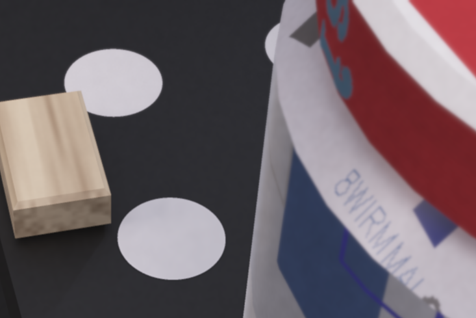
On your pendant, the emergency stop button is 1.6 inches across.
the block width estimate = 0.8 inches.
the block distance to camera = 11.3 inches.
